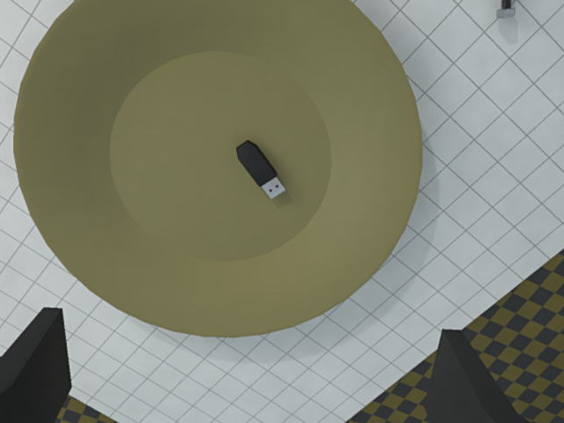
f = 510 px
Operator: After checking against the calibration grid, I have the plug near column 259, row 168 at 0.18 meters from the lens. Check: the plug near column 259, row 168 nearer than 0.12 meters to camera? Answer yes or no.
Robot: no
